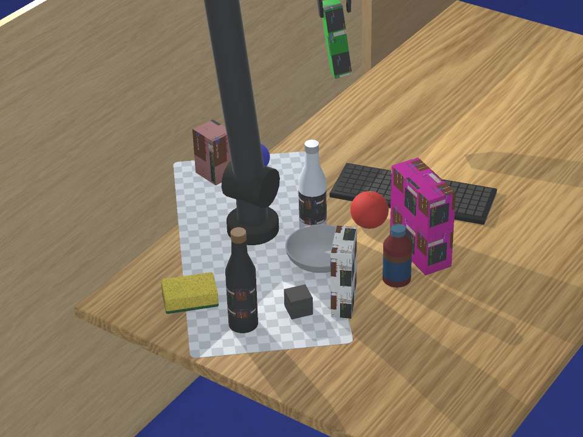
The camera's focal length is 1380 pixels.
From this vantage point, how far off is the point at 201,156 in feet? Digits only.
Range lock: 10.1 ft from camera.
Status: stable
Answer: 10.1
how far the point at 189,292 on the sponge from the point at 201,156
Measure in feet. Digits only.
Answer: 1.5
